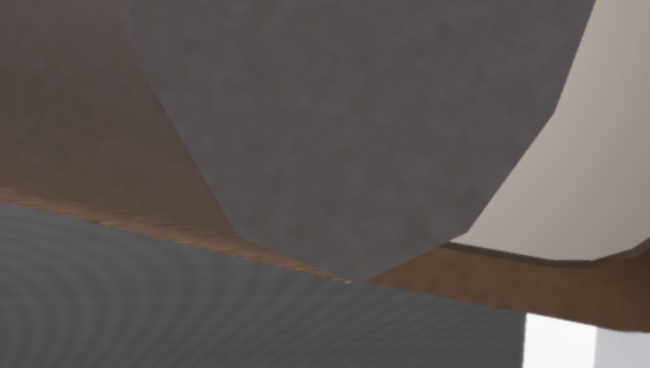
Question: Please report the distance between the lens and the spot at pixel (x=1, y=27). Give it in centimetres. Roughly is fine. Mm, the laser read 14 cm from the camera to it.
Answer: 14

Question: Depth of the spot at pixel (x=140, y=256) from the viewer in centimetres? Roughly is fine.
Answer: 295

